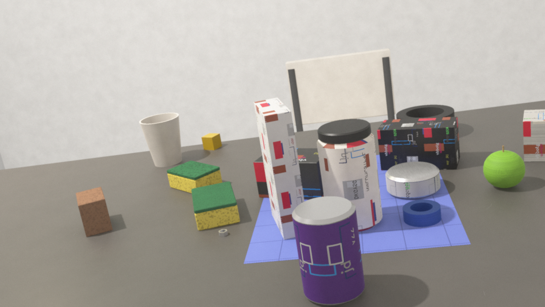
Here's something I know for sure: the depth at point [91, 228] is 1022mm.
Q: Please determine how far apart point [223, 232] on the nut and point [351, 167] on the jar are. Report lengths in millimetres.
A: Straight line: 228mm.
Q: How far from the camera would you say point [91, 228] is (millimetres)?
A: That's 1022mm.
